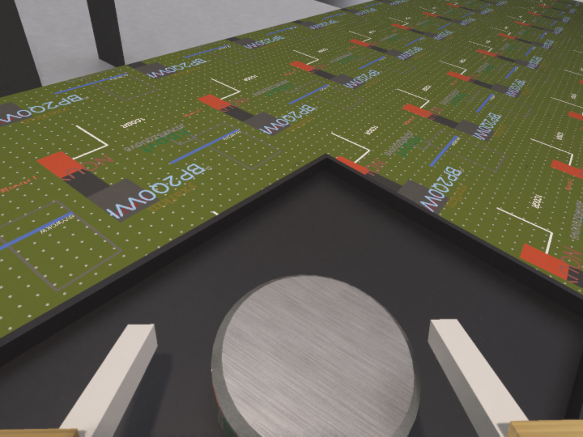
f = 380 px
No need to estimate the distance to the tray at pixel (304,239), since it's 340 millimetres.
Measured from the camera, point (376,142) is 495 millimetres away.
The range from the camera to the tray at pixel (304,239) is 340 millimetres.
